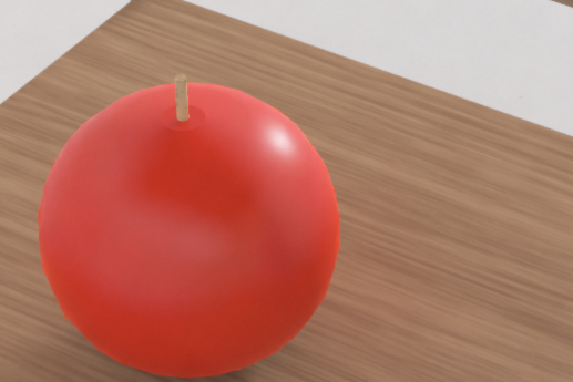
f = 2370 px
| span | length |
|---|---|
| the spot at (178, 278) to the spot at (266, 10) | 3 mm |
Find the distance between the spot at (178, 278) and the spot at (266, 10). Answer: I think there's been a mix-up: it looks like 543 mm, not 3 mm.
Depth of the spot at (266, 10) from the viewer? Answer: Approx. 1019 mm.
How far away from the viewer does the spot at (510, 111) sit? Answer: Approx. 957 mm.
